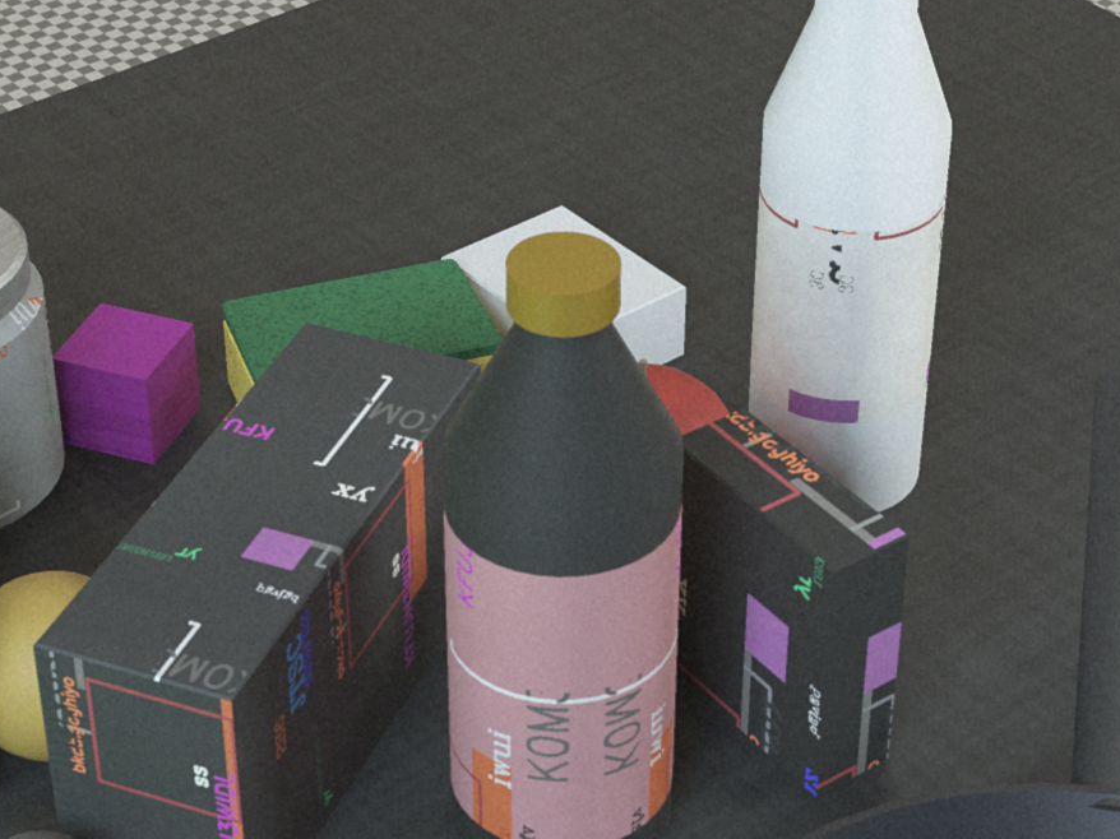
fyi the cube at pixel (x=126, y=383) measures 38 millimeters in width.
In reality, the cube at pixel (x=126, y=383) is 38 millimeters wide.
